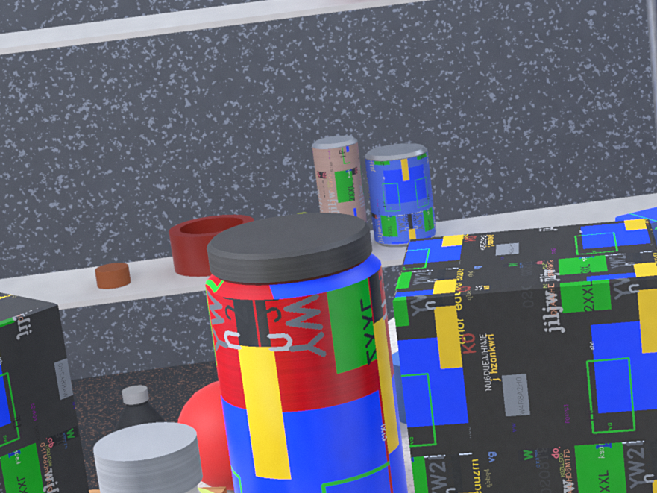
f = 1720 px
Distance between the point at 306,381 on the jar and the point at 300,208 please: It comes to 281.1 cm.
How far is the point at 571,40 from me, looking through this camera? I'd estimate 353.9 cm.
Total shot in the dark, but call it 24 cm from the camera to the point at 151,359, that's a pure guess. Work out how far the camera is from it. It's about 365.1 cm away.
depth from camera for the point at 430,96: The depth is 355 cm.
